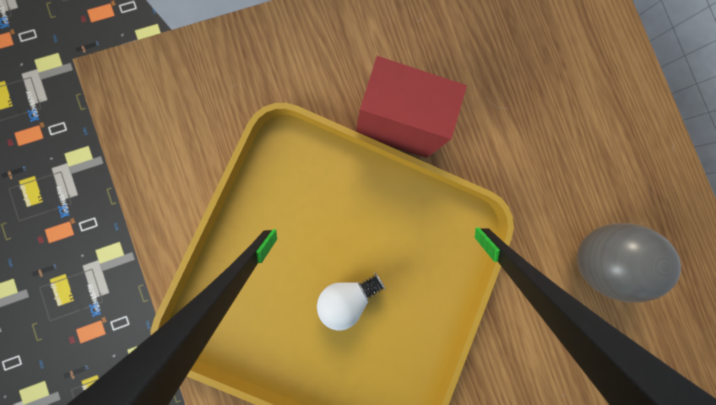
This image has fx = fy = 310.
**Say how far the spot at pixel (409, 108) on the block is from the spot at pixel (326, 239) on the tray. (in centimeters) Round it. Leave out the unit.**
13

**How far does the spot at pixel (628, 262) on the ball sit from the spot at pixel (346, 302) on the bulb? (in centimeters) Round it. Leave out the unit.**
21

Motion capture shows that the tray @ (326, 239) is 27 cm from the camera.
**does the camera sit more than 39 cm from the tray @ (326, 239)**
No

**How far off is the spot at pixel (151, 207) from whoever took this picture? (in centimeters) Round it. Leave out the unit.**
27

